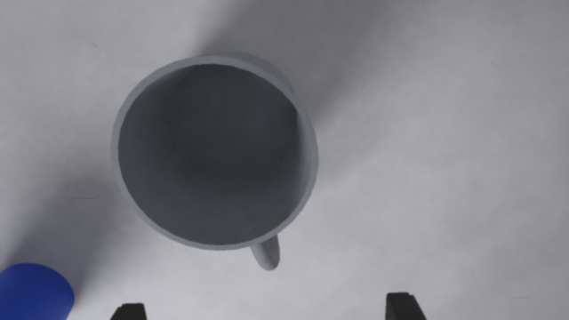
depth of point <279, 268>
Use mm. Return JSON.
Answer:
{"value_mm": 269}
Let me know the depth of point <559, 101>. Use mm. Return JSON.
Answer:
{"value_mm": 234}
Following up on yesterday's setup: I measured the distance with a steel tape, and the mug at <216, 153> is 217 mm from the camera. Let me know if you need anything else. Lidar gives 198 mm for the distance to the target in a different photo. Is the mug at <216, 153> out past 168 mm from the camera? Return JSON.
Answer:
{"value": true}
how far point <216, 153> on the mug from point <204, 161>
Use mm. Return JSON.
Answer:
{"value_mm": 10}
